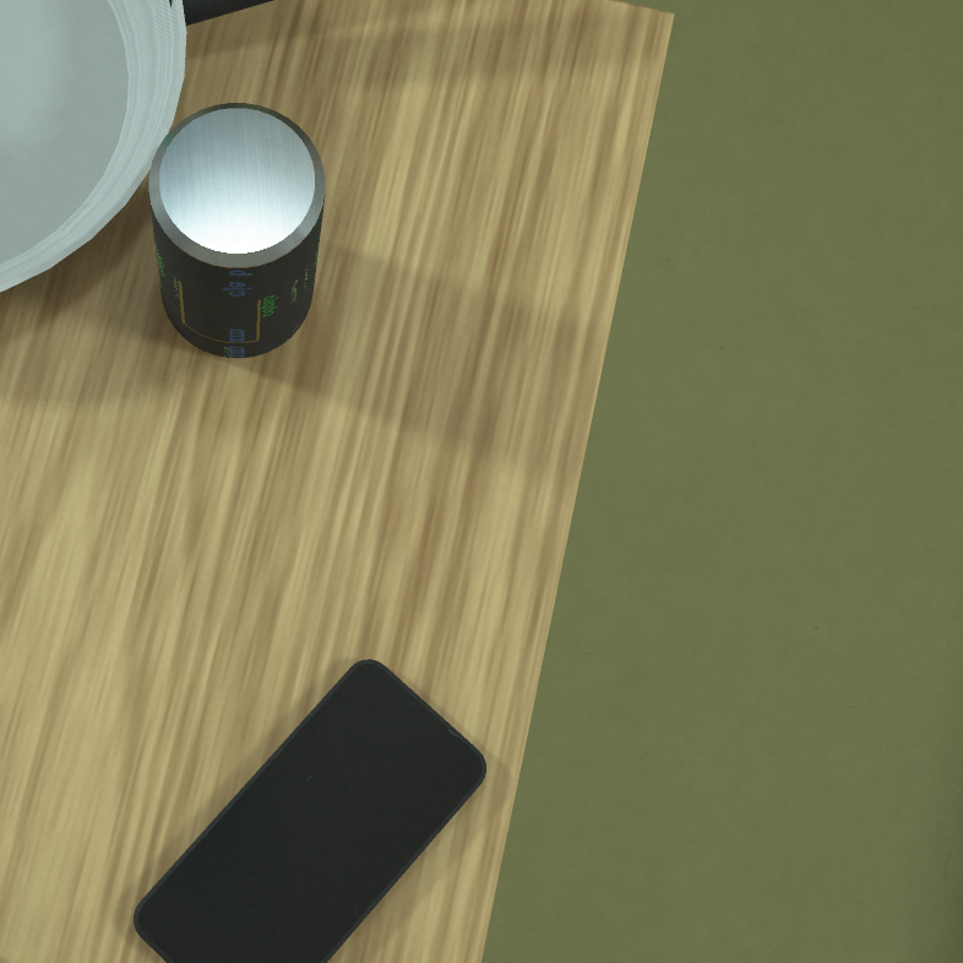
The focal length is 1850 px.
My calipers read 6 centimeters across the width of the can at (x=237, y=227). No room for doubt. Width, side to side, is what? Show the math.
Actual span ≈ 6.0 cm, as given
No estimate is needed, so the answer is 6.0 cm.
